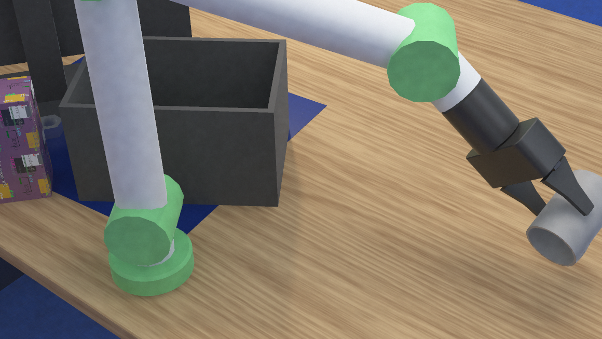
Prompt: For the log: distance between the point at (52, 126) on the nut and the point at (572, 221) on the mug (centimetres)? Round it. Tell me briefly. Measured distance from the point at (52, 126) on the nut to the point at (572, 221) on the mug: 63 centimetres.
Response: Using the given value, 63 centimetres.

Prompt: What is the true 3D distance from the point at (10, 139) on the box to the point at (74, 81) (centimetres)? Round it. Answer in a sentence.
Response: I get 9 centimetres.

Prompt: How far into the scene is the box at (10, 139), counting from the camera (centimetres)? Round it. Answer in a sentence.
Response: That's 96 centimetres.

